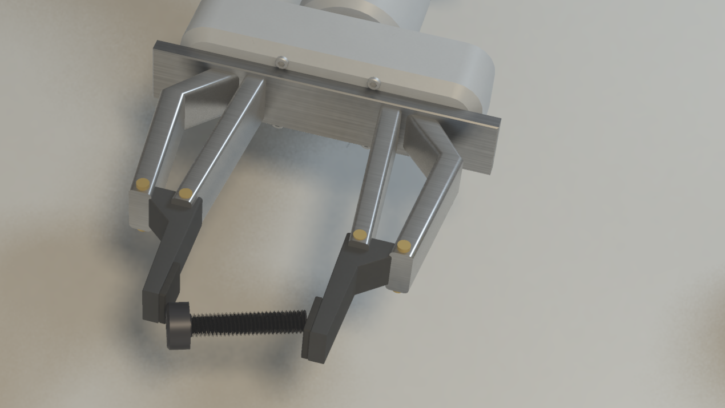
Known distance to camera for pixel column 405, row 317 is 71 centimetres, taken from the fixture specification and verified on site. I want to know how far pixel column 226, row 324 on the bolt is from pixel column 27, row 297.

13.9 centimetres

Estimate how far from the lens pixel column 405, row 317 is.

71 centimetres

